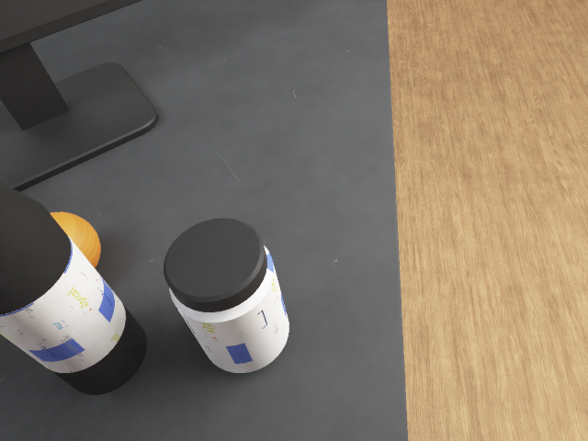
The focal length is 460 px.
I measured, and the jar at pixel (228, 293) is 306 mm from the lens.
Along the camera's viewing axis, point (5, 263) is 270 mm out.
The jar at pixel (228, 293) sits 306 mm from the camera.
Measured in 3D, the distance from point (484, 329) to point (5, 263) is 1421 mm.
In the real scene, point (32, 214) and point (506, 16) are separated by 2908 mm, point to point.
